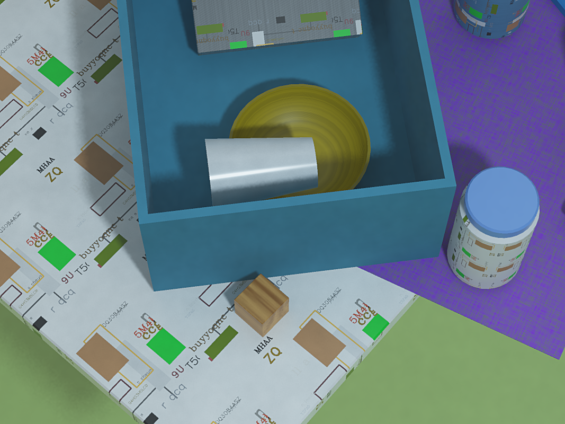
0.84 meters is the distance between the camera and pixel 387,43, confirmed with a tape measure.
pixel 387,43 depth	0.84 meters.
